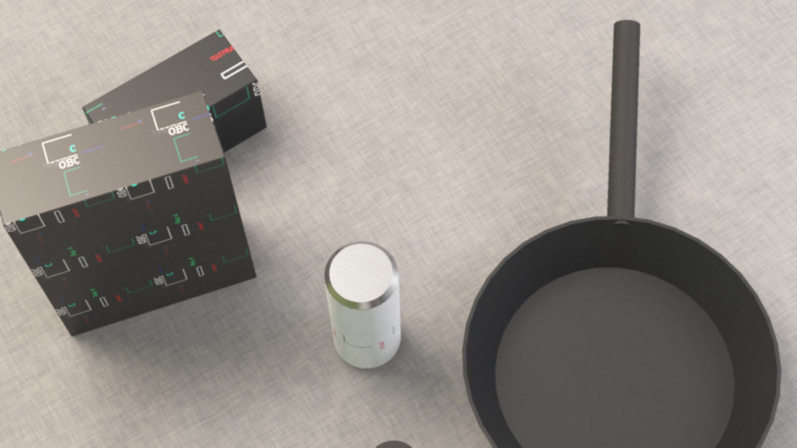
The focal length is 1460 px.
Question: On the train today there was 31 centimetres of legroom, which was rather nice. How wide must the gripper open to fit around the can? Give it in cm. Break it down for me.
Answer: Depth ≈ 105.6 cm
Edge pixels: (329, 306), (399, 303)
Apparent size = √((399 − 329)² + (306 − 303)²) = 70 px
Physical size = depth × apparent size / focal length = 105.6 × 70 / 1460 = 5.1 cm
